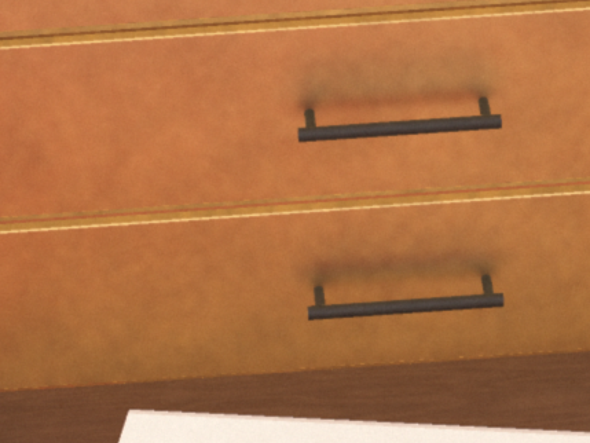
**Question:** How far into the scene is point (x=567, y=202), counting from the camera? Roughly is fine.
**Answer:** 2.3 m.

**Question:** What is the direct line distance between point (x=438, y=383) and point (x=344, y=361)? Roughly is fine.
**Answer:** 0.1 m.

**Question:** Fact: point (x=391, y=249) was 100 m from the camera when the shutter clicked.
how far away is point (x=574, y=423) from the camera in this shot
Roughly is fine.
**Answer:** 2.5 m.

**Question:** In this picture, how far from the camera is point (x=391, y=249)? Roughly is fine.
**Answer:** About 2.3 m, going by the photo. Is 100 m a typo?

